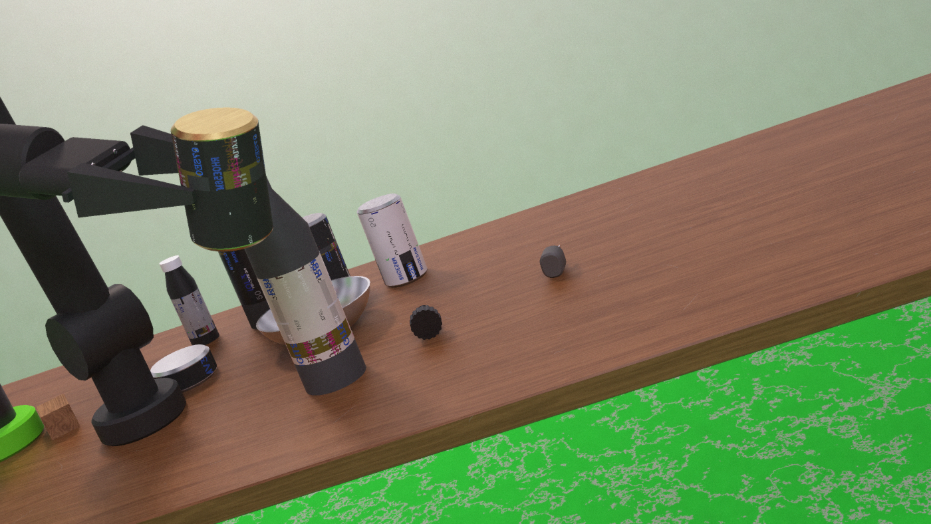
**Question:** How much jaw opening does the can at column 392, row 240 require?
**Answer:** 6 cm.

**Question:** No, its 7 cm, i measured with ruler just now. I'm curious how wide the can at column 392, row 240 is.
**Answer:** 7 cm.

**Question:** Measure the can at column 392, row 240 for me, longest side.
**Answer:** 14 cm.

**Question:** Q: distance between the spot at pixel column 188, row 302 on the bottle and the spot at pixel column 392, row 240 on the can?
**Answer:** 35 cm.

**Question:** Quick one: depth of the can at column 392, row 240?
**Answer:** 154 cm.

